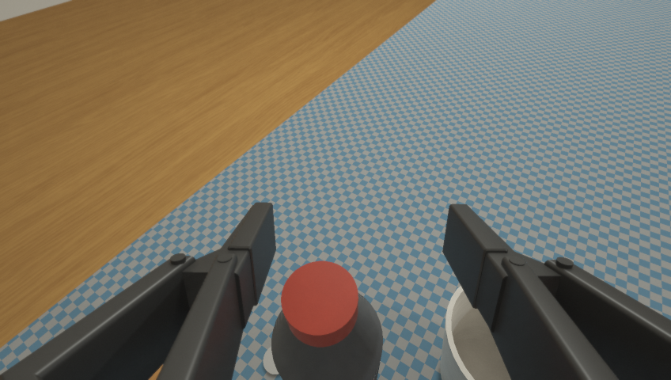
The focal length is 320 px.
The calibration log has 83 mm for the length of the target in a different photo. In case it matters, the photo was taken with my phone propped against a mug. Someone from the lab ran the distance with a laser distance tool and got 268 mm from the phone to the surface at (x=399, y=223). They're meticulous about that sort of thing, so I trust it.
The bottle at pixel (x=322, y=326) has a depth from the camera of 94 mm.
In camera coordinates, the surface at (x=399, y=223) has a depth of 268 mm.
